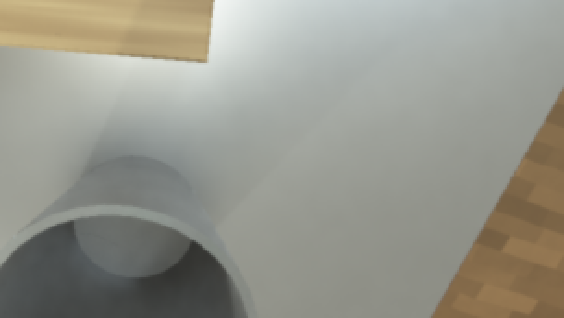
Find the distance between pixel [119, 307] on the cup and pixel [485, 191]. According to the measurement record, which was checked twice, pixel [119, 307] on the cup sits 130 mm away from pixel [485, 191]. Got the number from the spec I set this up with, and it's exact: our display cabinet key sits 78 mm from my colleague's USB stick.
130 mm
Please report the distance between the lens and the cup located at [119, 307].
182 mm
